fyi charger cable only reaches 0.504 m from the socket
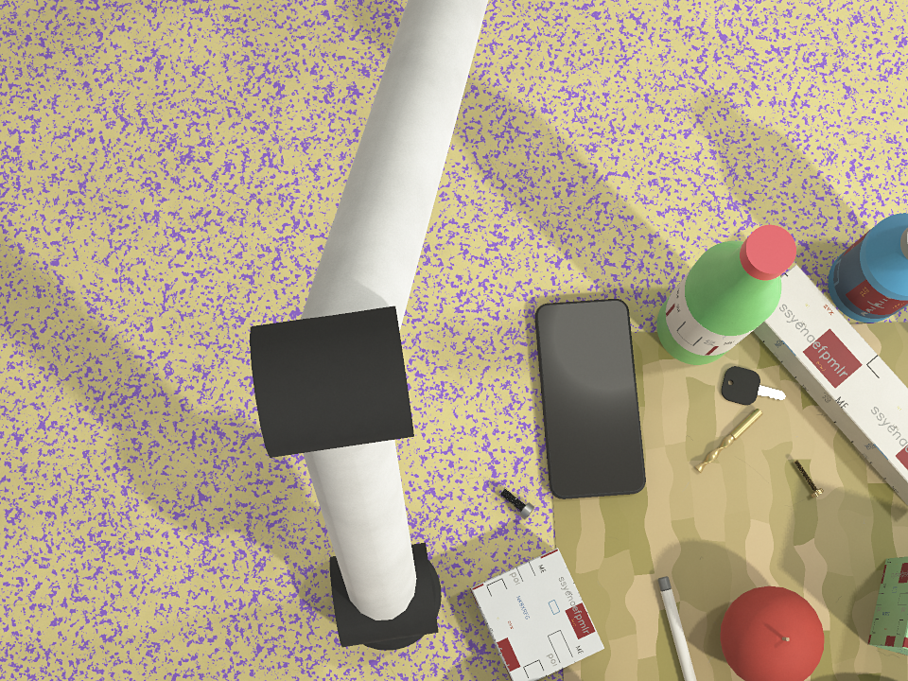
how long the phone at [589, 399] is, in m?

Roughly 0.146 m.

